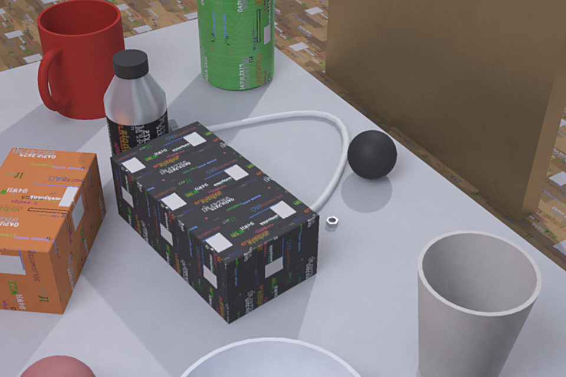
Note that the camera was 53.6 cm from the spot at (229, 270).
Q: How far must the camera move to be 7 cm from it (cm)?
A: 46.6 cm
